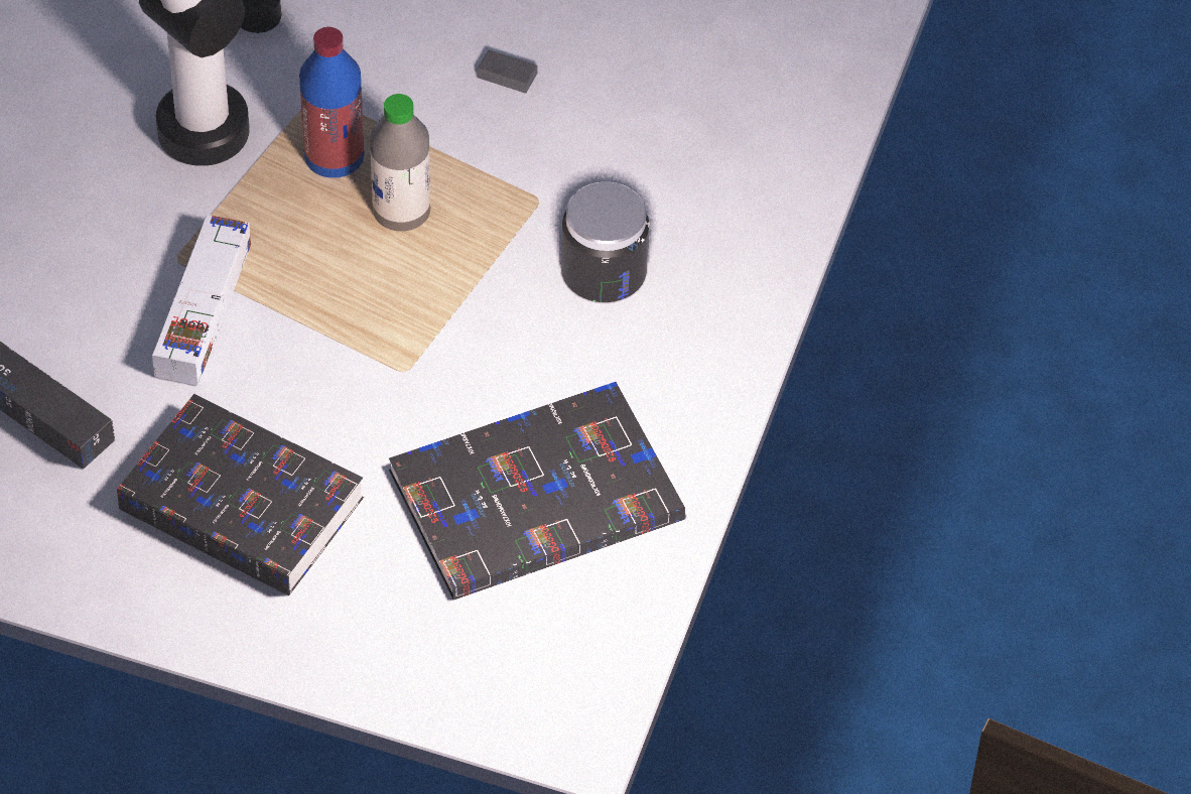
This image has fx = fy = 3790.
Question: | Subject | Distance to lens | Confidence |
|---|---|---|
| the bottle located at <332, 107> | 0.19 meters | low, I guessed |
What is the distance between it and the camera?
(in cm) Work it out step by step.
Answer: Real span: about 6.1 cm
Opposite edges: (302, 104), (361, 101)
Span in the image = sqrt((361 - 302)^2 + (104 - 101)^2) = 59 px
Distance from the camera = focal length * real span / span in the image = 3790 * 6.1 / 59 = 391.8 cm
